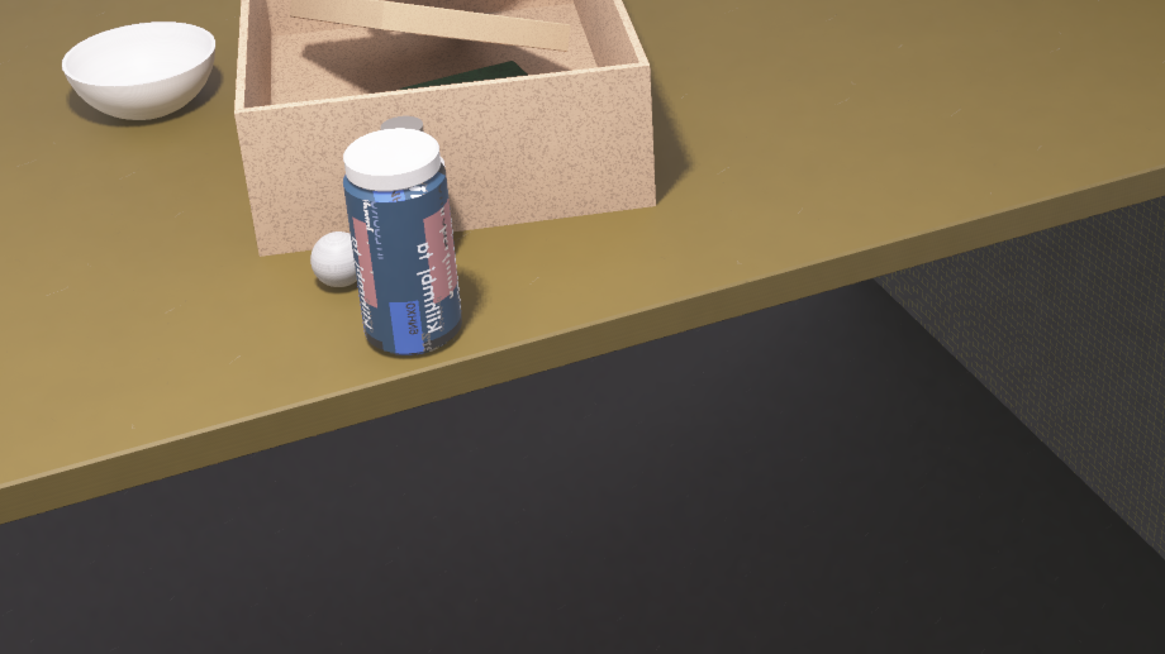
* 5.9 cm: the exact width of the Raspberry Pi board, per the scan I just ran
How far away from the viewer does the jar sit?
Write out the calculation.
Actual span ≈ 6.5 cm
Endpoints: (352, 247), (452, 236)
Span in the image = sqrt((452 - 352)^2 + (247 - 236)^2) = 101 px
Focal length ≈ 1720 px
Distance = focal length * actual span / span in the image = 1720 * 6.5 / 101 = 110.7 cm
